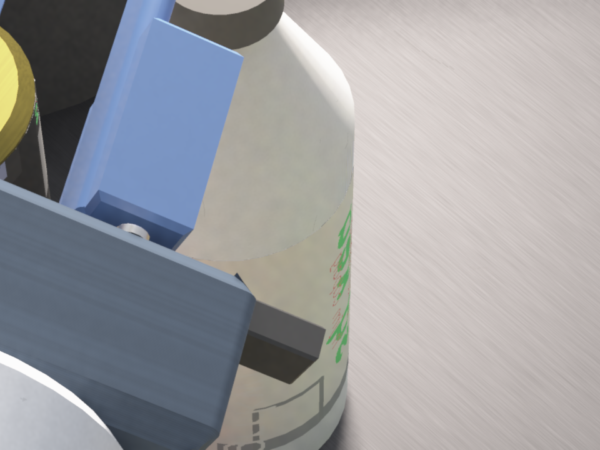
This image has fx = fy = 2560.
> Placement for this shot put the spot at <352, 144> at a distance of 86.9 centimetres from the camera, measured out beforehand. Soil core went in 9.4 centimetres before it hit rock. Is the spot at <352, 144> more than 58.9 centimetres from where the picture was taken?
Yes.
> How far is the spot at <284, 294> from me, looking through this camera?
88.5 centimetres.
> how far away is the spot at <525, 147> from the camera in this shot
107.5 centimetres.
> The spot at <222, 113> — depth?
50.6 centimetres.
